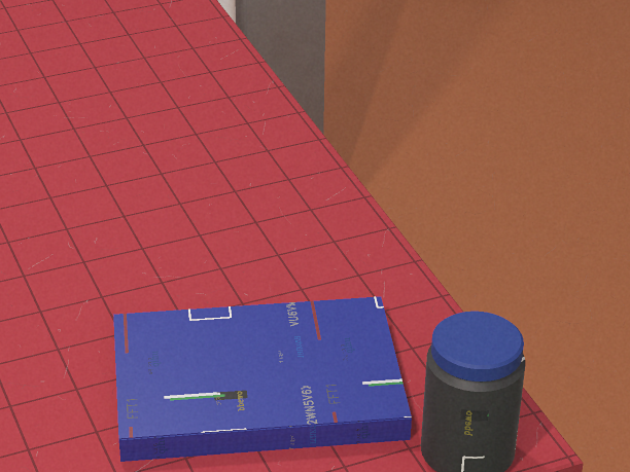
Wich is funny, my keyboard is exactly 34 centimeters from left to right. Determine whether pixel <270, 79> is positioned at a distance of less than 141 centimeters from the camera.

no

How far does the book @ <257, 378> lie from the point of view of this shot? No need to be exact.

125 centimeters

